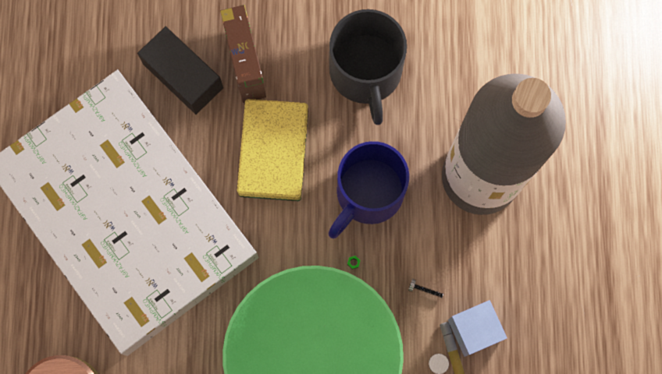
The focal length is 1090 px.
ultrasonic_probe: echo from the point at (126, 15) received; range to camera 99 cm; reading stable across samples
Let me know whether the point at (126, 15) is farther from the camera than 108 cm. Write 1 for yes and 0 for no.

0

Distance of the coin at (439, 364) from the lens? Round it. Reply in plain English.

The coin at (439, 364) has a depth from the camera of 92 cm.

